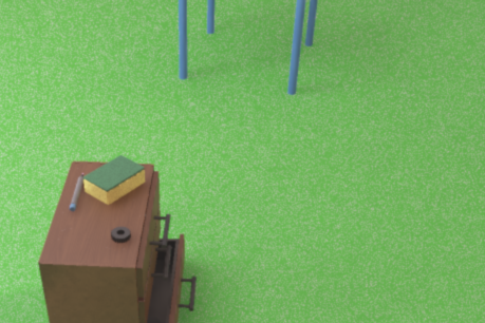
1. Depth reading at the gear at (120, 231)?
around 1.43 m
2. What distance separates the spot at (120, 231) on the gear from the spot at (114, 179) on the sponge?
around 0.14 m
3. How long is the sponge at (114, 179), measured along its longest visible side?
around 0.12 m
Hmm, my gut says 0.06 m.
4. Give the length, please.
around 0.12 m
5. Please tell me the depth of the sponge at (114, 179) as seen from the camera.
around 1.51 m
